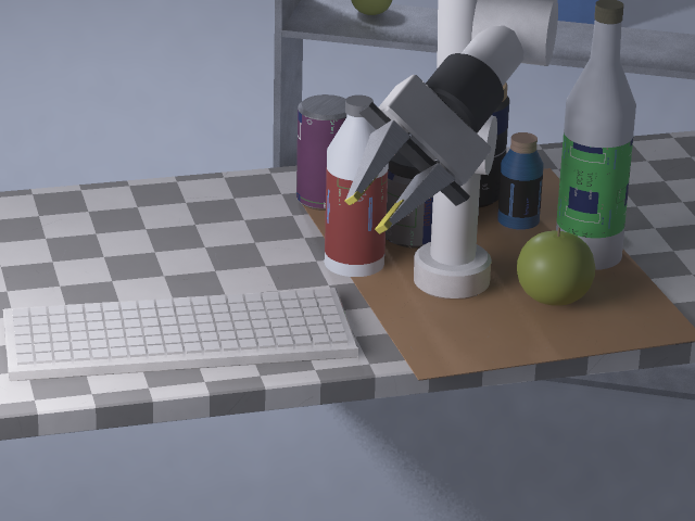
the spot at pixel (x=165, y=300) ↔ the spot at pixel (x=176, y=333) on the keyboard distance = 0.2 ft
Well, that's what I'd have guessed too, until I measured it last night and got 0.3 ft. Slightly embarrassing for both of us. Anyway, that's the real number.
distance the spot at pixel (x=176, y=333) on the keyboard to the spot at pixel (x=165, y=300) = 0.3 ft
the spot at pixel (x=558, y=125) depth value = 20.3 ft
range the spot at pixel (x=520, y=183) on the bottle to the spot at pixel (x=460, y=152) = 2.3 ft
